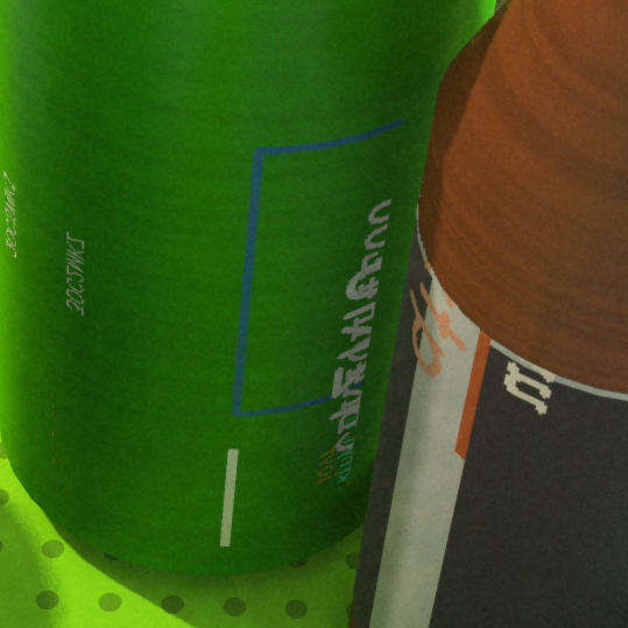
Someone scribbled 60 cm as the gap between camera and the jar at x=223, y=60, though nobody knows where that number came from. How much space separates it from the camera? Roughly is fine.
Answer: approx. 26 cm
